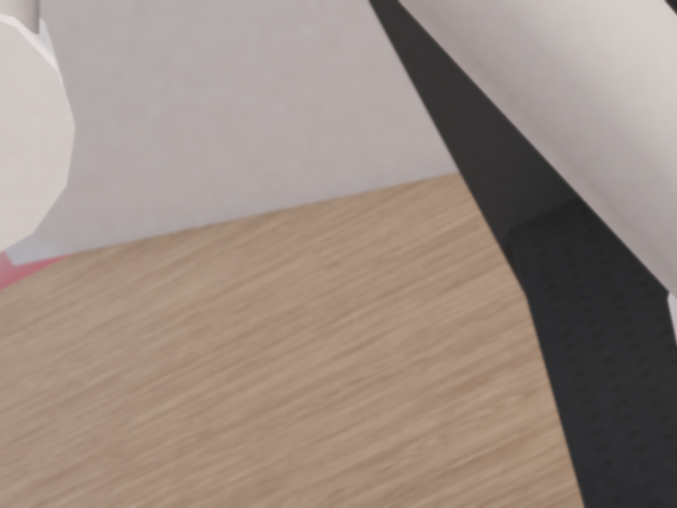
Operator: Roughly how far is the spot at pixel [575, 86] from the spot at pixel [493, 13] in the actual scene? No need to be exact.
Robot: My estimate is 3 centimeters.
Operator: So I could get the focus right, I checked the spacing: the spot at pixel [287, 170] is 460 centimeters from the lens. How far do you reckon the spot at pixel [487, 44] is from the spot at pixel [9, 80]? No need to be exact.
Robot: I get 14 centimeters.
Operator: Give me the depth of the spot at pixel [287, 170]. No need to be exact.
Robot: 460 centimeters from the camera.
